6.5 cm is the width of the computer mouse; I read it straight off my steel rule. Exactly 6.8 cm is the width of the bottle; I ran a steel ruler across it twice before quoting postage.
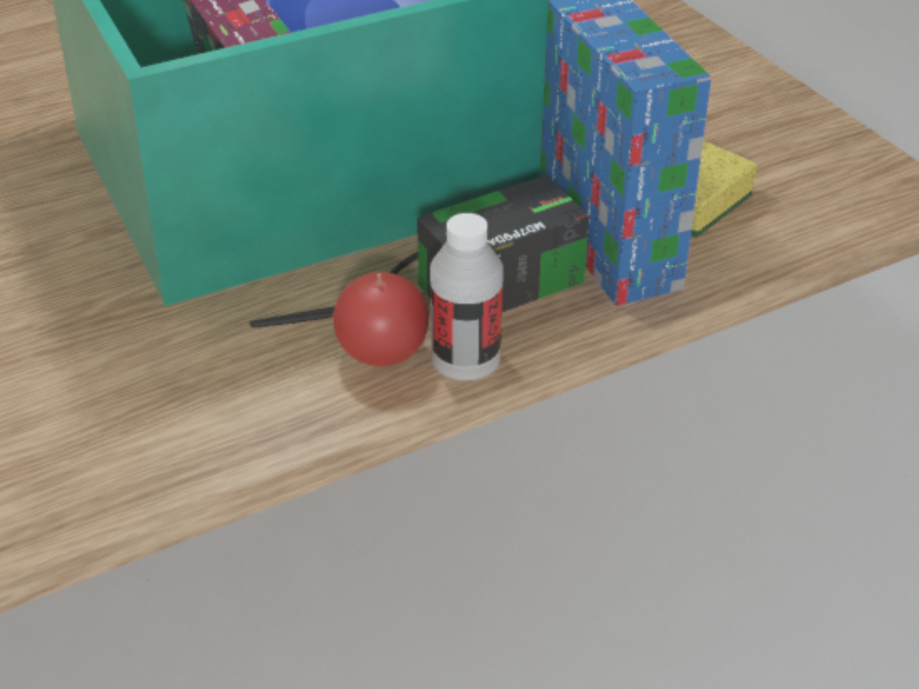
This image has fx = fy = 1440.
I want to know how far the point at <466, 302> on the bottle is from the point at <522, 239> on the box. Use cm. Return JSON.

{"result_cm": 13.2}

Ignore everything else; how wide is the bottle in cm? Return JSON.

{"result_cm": 6.8}

